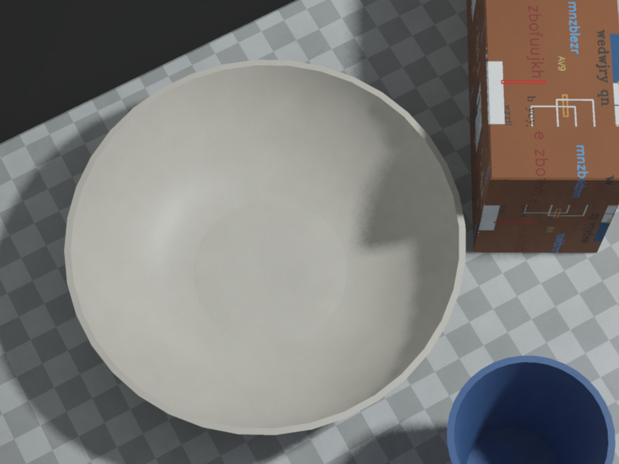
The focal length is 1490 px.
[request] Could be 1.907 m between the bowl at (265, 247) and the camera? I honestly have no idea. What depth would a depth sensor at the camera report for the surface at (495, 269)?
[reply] 0.739 m
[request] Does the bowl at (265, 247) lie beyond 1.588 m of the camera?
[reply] no
